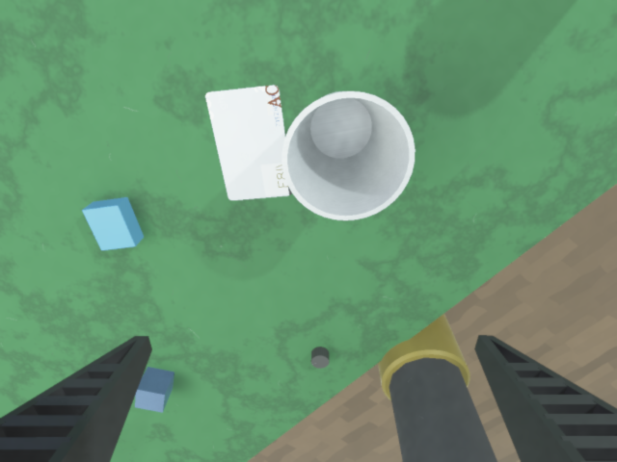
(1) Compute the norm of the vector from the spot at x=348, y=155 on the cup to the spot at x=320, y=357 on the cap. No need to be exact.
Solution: Roughly 8 inches.
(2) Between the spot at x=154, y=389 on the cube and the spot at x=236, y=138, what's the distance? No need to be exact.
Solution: Straight line: 11 inches.
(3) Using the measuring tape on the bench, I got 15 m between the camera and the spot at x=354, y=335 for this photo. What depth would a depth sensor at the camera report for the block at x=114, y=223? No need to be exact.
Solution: 12 inches.
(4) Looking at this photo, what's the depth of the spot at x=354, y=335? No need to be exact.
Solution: I think there's been a mix-up: it looks like 15 inches, not 15 m.
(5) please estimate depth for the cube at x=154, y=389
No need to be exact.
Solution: 15 inches from the camera.
